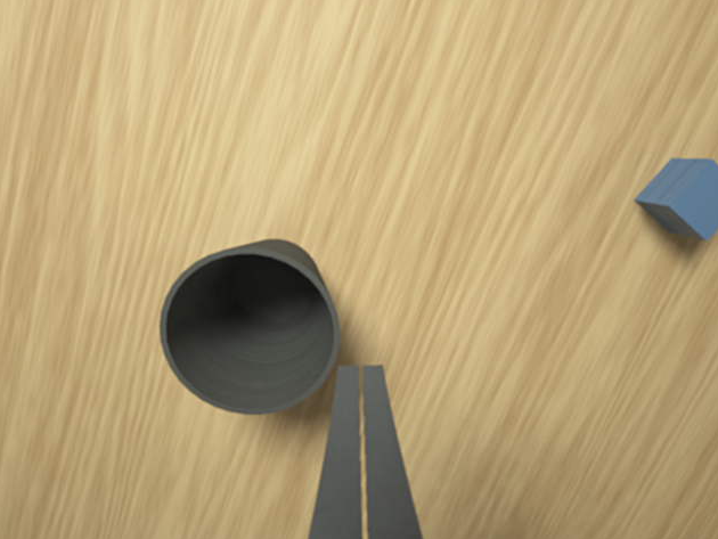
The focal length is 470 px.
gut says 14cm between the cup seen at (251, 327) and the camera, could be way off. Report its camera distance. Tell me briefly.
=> Measured from the camera, the cup seen at (251, 327) is 30.9cm away.
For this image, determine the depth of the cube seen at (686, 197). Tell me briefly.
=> In camera coordinates, the cube seen at (686, 197) has a depth of 28.2cm.
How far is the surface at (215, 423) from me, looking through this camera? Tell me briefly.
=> Measured from the camera, the surface at (215, 423) is 34.4cm away.
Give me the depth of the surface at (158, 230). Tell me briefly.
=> The z-distance from the camera to the surface at (158, 230) is 30.8cm.
